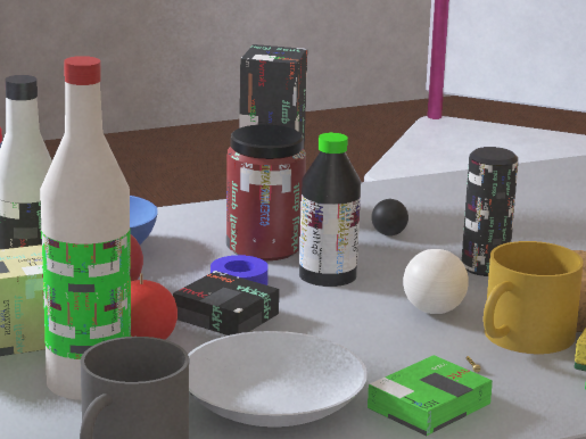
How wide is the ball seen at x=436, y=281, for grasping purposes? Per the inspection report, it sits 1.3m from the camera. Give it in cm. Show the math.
Depth ≈ 130.0 cm (from the question)
Opposite edges: (403, 281), (468, 281)
Size in pixels = 468 - 403 = 65 px
Focal length ≈ 1560 px
Real size = depth * size in pixels / focal length = 130.0 * 65 / 1560 = 5.4 cm
